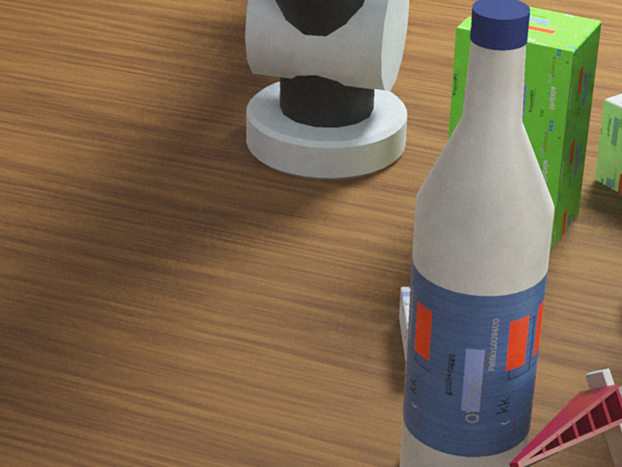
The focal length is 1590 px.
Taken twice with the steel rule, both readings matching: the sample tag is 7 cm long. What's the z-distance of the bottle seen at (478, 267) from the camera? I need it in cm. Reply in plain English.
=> The distance from the camera to the bottle seen at (478, 267) is 85.1 cm.
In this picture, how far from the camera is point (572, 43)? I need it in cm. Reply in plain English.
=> Point (572, 43) is at a depth of 112.7 cm.
